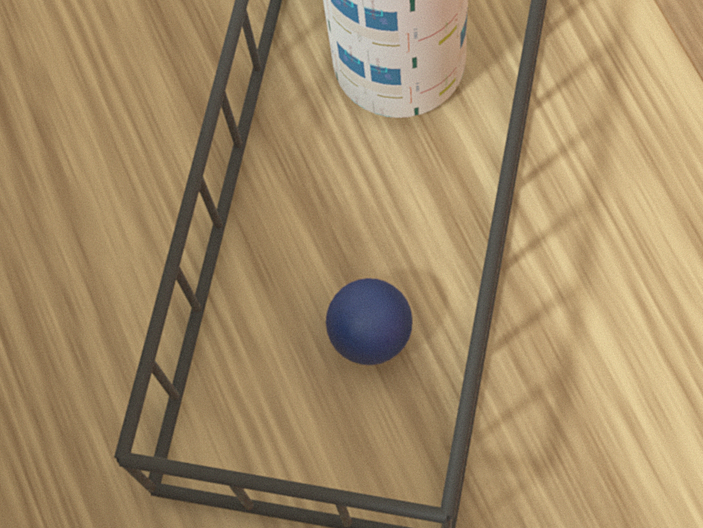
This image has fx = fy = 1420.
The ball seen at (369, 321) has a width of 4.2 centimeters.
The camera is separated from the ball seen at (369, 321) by 68.7 centimeters.
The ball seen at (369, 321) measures 4.2 centimeters across.
